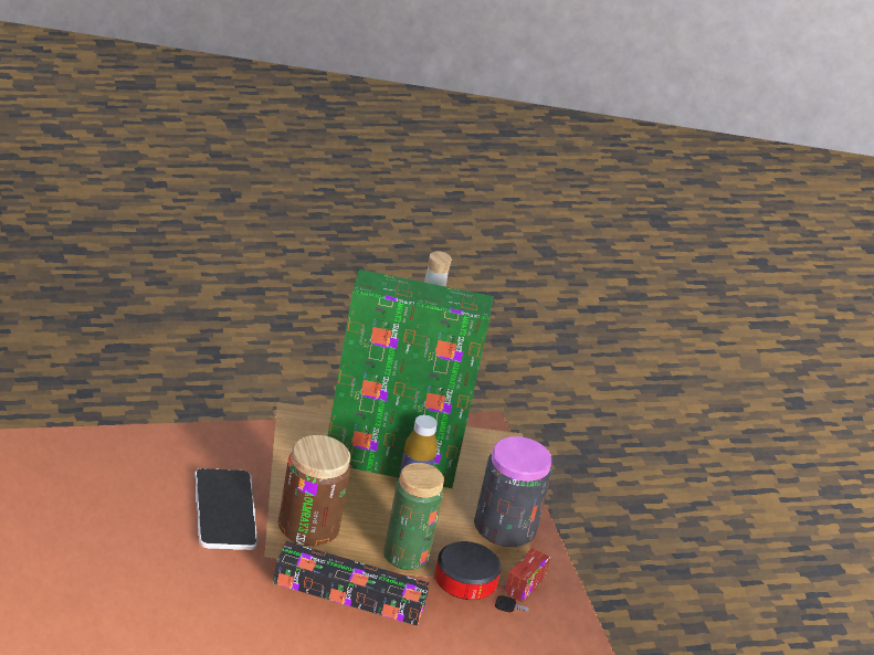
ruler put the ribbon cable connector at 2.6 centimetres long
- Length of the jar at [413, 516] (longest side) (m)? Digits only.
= 0.15
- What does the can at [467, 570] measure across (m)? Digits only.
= 0.08
